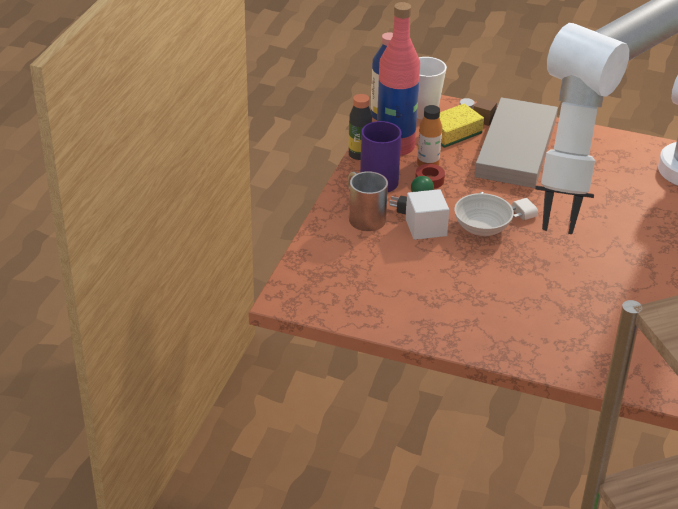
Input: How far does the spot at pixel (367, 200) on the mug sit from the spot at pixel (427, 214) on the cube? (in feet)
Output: 0.4 ft
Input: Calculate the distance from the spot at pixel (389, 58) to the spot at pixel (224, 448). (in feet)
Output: 3.5 ft
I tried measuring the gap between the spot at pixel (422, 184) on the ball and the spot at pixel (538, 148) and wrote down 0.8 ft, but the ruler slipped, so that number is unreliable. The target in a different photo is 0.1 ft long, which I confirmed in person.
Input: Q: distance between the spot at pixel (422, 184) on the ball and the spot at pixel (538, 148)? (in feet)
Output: 0.9 ft
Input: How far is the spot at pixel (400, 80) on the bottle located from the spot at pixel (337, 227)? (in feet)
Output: 1 ft
